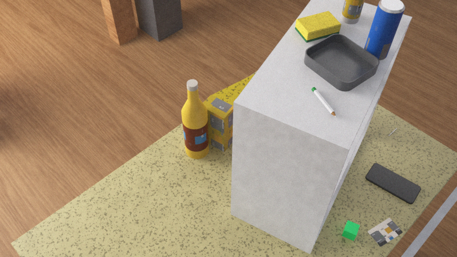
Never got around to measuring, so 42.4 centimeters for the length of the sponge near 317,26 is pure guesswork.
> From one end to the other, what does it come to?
9.7 centimeters
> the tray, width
14.2 centimeters
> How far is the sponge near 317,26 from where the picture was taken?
100.8 centimeters
